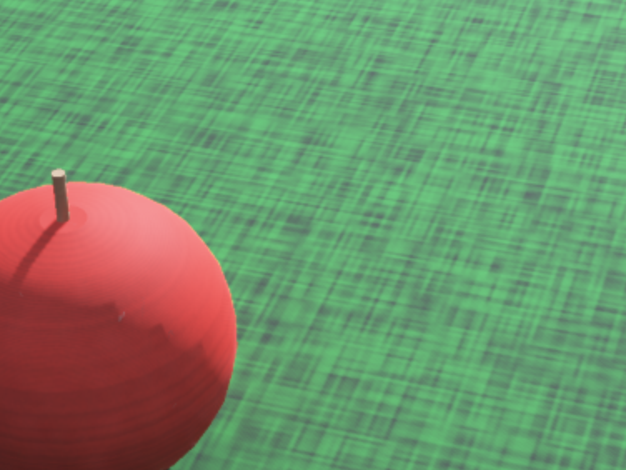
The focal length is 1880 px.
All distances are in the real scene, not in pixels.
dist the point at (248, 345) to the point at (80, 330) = 78 mm
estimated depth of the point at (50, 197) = 354 mm
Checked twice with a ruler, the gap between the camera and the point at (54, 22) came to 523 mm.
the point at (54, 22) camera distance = 523 mm
